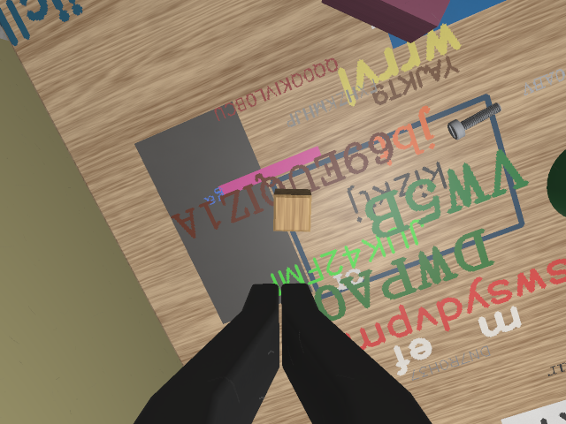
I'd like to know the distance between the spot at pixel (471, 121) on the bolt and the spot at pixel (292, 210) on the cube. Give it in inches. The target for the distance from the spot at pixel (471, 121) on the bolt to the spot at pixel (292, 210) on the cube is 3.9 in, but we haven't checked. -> 4.6 in
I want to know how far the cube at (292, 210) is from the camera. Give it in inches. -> 8.7 in
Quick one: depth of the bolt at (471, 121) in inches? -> 8.7 in
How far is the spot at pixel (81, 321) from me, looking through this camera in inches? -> 18.3 in
